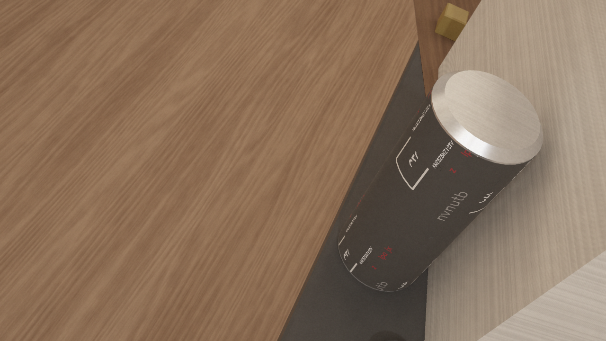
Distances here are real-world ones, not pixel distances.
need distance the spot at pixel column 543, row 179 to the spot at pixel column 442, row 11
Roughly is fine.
29 centimeters
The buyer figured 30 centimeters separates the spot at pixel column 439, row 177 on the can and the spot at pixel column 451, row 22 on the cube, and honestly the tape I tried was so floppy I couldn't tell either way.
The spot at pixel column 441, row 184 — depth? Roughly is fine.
26 centimeters
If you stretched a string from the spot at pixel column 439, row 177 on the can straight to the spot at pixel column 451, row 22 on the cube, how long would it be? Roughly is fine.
28 centimeters
